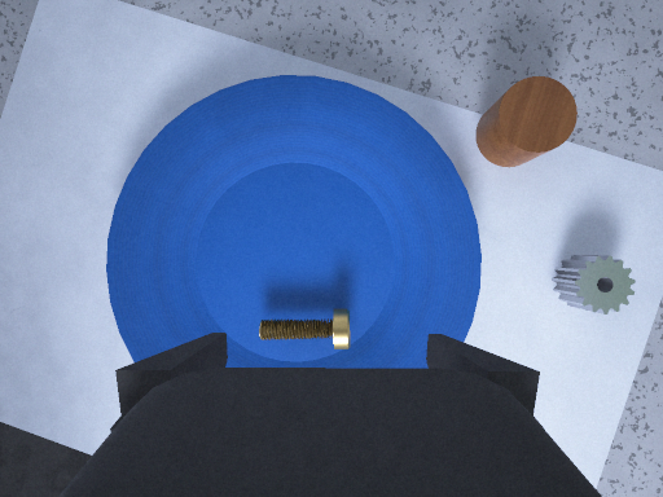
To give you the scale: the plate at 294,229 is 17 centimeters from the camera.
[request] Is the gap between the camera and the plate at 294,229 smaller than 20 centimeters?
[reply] yep
